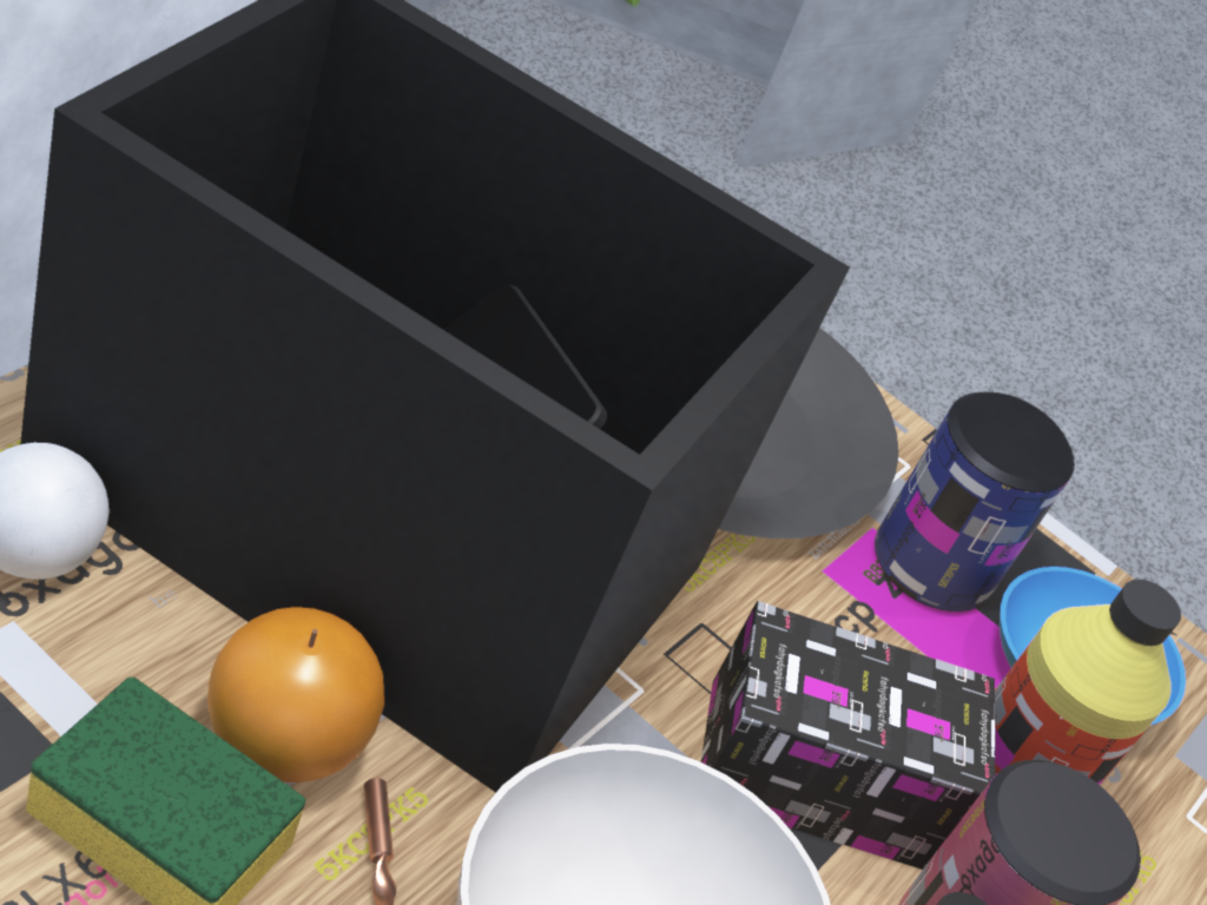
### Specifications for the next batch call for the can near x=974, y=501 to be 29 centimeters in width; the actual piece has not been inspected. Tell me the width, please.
The can near x=974, y=501: about 7.2 centimeters.

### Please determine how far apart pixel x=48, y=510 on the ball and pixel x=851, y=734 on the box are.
Roughly 38.3 centimeters in a straight line.

